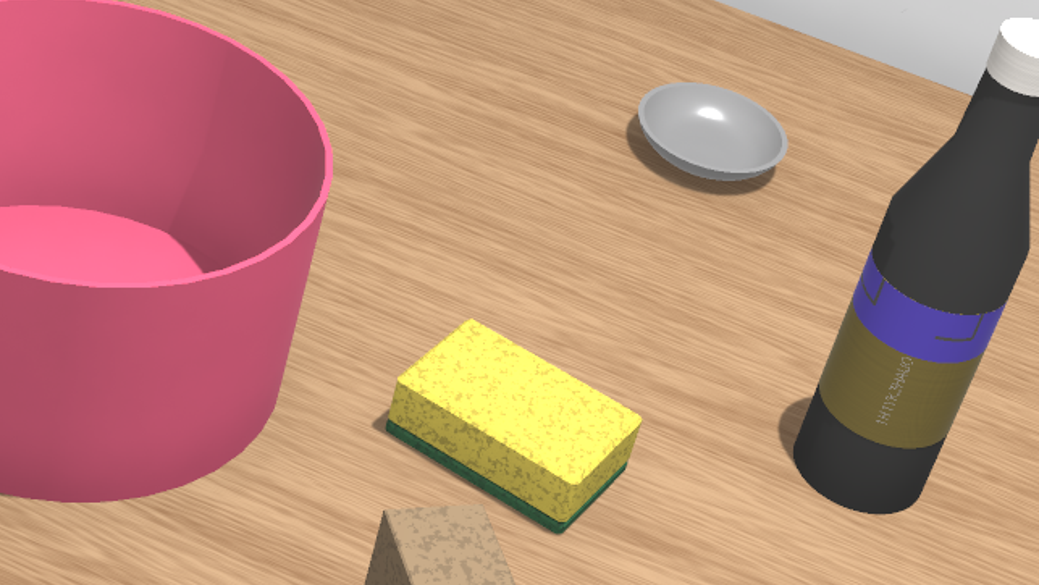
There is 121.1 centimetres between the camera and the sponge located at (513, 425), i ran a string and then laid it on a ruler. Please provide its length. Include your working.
Distance from the camera = 121.1 cm (from the question)
Edge pixels: (414, 363), (611, 483)
Apparent size = sqrt((611 - 414)^2 + (483 - 363)^2) = 231 px
Focal length: about 2400 px
Physical size = distance from the camera * apparent size / focal length = 121.1 * 231 / 2400 = 11.7 cm
